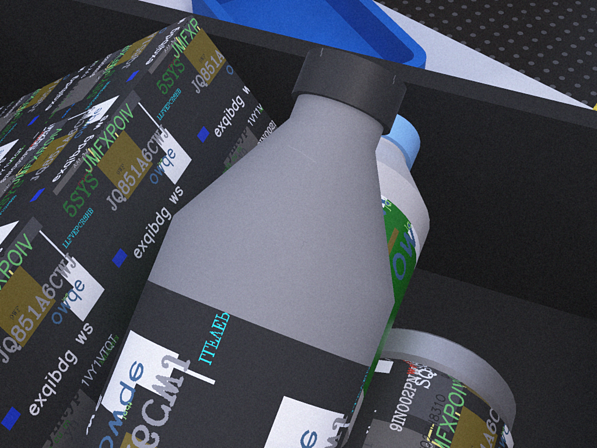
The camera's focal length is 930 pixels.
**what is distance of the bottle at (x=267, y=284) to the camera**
about 22.5 centimetres

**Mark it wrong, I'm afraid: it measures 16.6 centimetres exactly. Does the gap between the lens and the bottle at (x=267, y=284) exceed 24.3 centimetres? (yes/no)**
no

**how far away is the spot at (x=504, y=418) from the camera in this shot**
about 26.1 centimetres

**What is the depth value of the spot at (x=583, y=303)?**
about 33.1 centimetres

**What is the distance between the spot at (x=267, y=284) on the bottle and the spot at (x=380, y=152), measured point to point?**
about 10.3 centimetres

